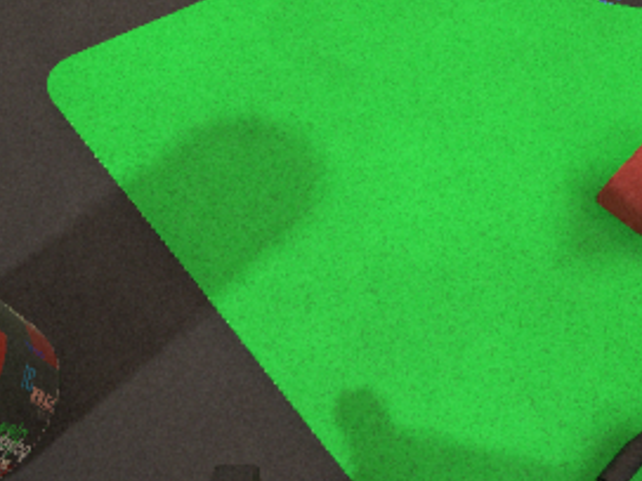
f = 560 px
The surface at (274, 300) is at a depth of 185 millimetres.
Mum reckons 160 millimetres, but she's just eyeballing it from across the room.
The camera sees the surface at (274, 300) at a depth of 185 millimetres.
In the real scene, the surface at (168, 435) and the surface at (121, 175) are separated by 91 millimetres, point to point.
